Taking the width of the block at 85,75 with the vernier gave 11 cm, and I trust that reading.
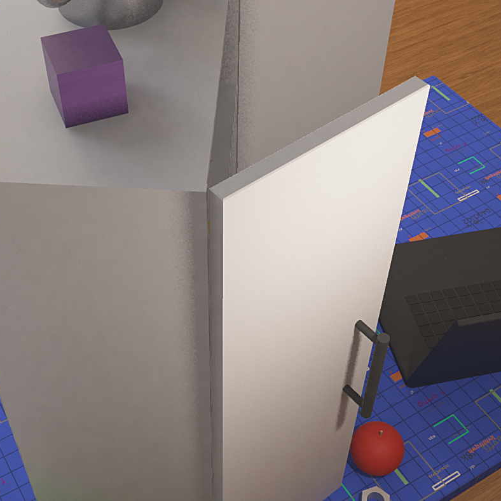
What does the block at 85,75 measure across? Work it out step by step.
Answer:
Physical size ~ 11.0 cm (as stated)
Answer: 11.0 cm
